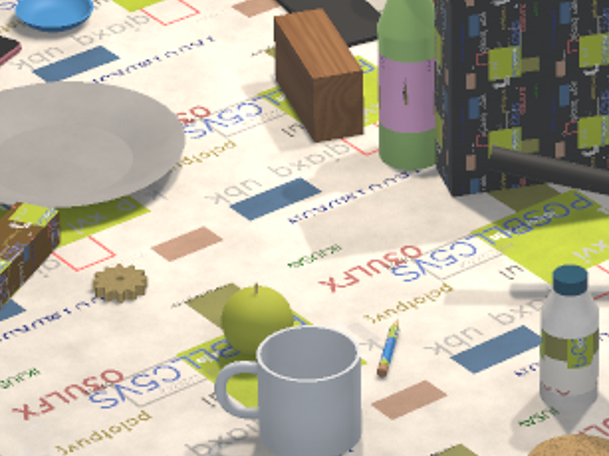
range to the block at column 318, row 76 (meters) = 4.05
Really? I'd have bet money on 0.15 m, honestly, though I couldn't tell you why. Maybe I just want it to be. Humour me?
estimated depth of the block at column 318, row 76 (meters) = 4.05
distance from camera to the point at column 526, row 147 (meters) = 3.98
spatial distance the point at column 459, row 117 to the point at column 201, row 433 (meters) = 0.46
